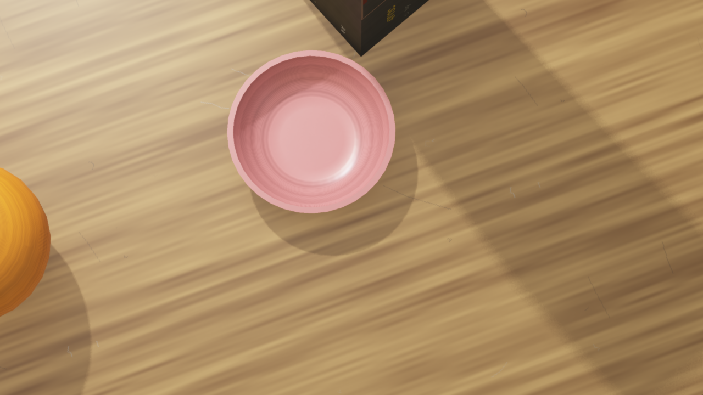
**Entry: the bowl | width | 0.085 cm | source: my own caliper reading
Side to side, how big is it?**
I think there's been a mix-up: it looks like 0.085 m, not 0.085 cm.

